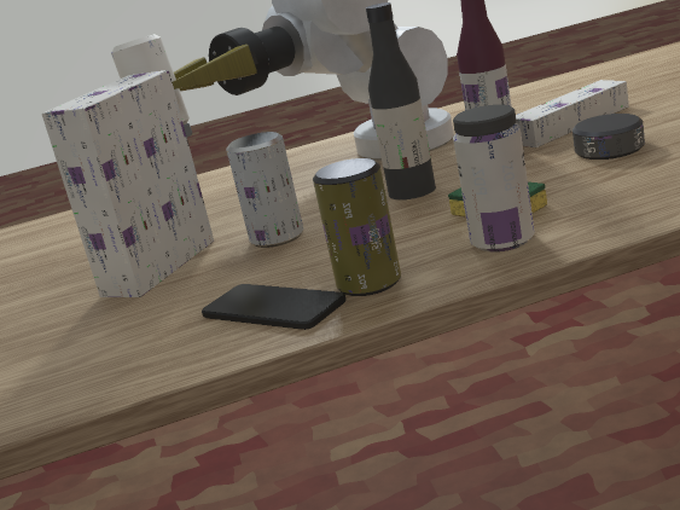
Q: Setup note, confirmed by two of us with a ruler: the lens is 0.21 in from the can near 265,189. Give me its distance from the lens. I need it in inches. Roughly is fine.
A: 0.21 in can't be right. It looks like about 44 in.
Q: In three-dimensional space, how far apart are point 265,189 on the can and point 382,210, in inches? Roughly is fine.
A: 9 in
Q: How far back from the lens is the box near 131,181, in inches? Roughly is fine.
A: 42 in
